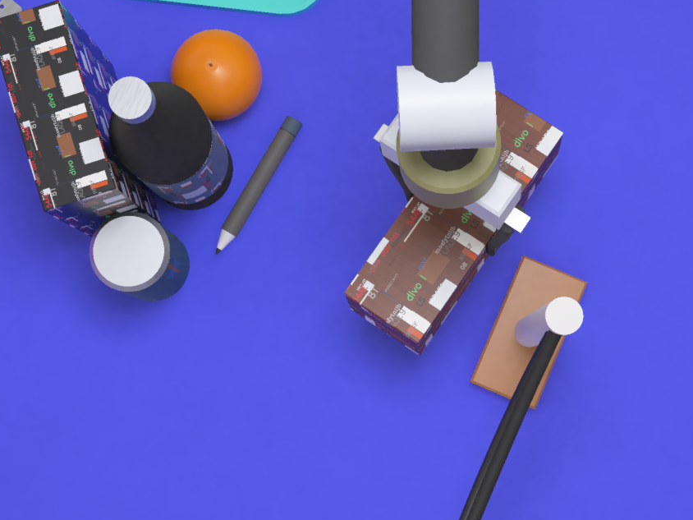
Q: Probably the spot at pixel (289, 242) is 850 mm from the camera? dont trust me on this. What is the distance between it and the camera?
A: I'd estimate 1255 mm.
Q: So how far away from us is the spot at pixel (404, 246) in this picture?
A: Estimated at 1104 mm.
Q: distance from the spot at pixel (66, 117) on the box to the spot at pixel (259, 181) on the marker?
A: Roughly 233 mm in a straight line.
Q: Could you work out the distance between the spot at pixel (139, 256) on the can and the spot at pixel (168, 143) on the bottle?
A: Somewhere around 131 mm.
